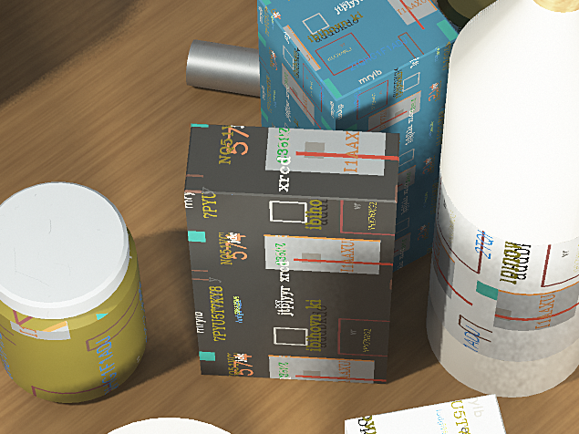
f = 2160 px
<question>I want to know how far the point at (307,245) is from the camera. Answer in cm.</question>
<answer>103 centimeters.</answer>
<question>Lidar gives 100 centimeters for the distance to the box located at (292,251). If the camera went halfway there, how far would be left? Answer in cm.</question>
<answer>50 centimeters.</answer>
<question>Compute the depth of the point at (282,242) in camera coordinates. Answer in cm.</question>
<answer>99.4 centimeters.</answer>
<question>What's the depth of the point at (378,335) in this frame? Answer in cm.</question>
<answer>106.3 centimeters.</answer>
